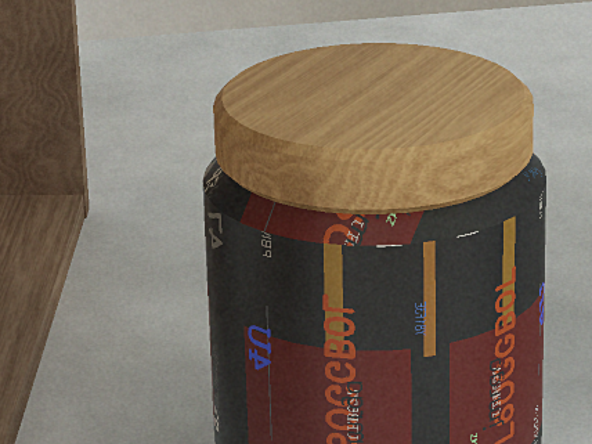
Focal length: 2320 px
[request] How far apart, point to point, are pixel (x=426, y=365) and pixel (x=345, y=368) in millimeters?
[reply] 18 mm.
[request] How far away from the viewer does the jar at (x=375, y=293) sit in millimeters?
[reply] 497 mm.
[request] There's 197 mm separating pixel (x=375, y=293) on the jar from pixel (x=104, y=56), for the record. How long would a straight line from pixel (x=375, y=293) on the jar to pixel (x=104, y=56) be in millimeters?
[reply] 197 mm.
